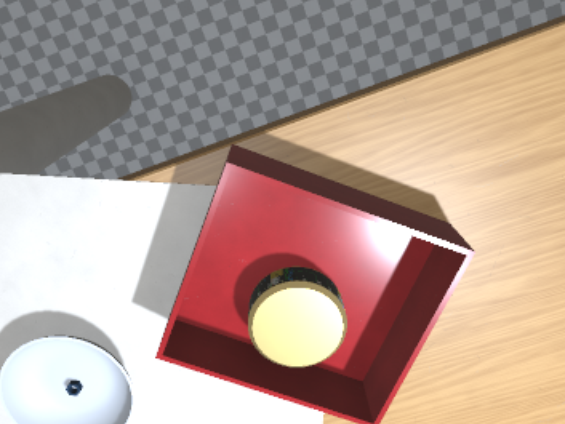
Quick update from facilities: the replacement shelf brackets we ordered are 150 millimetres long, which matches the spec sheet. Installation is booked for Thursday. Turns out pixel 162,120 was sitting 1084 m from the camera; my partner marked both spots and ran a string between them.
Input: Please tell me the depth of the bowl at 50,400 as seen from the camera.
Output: about 513 millimetres
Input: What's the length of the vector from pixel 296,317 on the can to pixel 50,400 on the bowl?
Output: about 267 millimetres
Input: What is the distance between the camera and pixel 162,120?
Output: That 1084 m doesn't fit this picture. I'd estimate 1084 millimetres.
